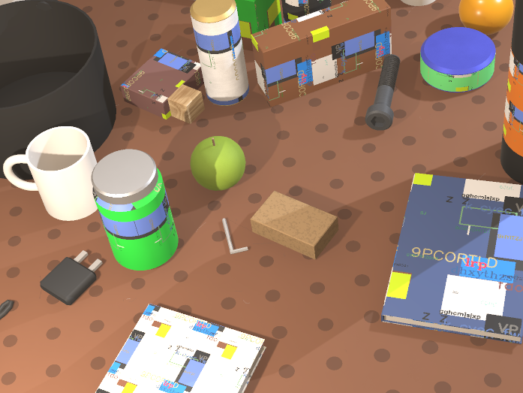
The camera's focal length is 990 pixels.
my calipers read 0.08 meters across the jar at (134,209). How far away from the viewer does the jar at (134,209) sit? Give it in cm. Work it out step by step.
Real size = 8.0 cm (from the question)
Opposite edges: (101, 219), (168, 200)
Size in the image = √((168 − 101)² + (219 − 200)²) = 70 px
Distance from the camera = focal length × real size ÷ size in the image = 990 × 8.0 ÷ 70 = 113.1 cm
